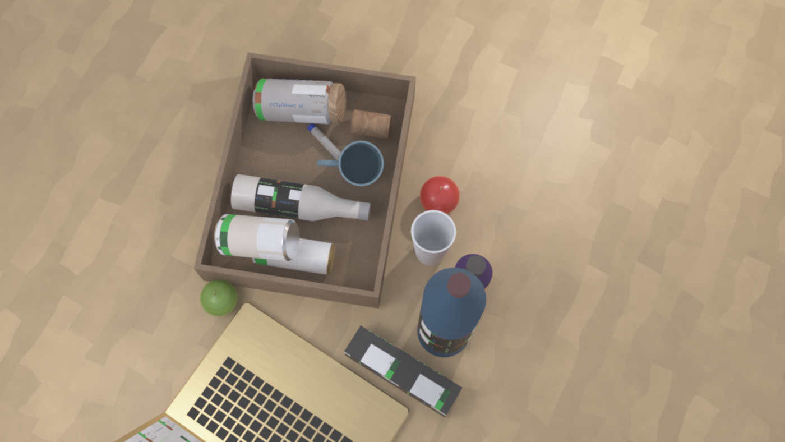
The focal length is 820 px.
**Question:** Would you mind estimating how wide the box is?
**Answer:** 5.4 centimetres

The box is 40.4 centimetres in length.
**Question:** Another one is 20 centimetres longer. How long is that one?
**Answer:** 60.4 centimetres

